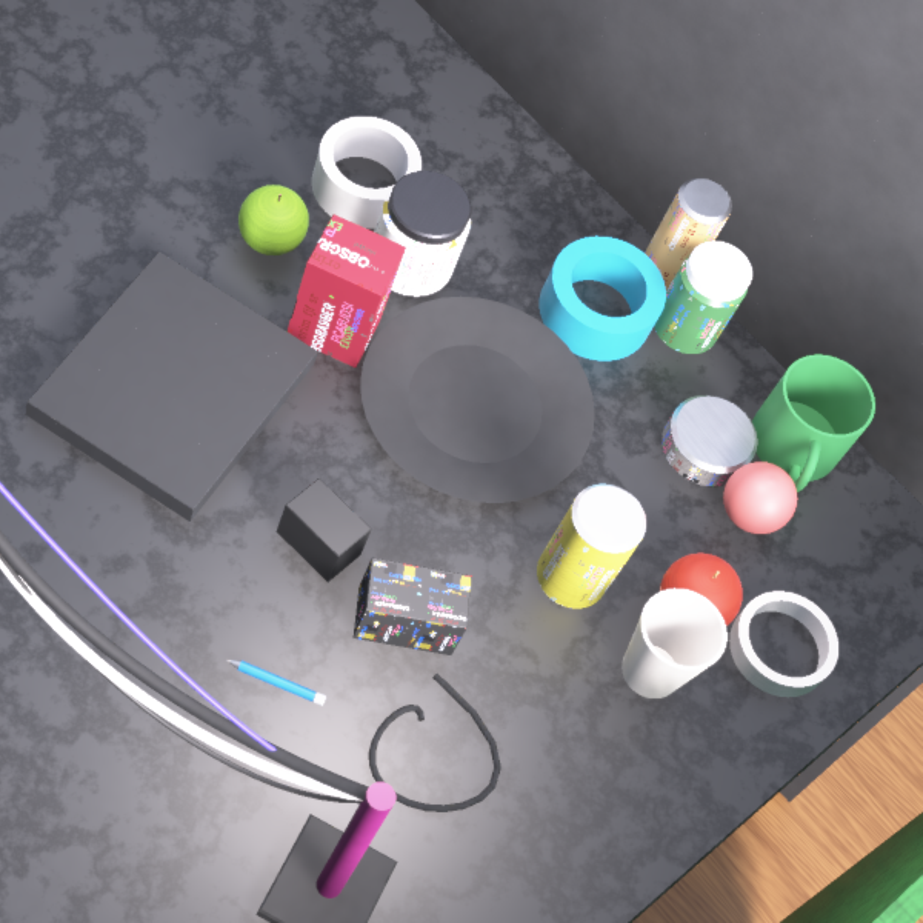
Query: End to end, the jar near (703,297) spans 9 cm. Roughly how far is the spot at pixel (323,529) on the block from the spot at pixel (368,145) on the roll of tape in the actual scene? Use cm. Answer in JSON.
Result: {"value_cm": 36}
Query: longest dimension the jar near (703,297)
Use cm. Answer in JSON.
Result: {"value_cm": 9}
